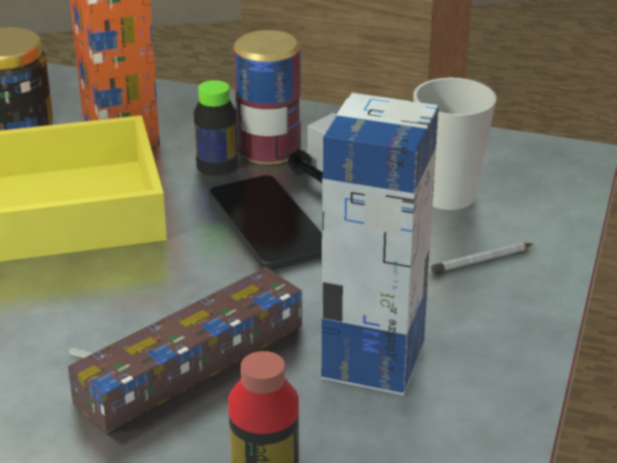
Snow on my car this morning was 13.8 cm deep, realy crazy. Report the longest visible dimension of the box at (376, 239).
23 cm
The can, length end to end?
13.4 cm
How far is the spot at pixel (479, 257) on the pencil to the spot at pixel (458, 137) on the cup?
11.4 cm
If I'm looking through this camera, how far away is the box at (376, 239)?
95 cm
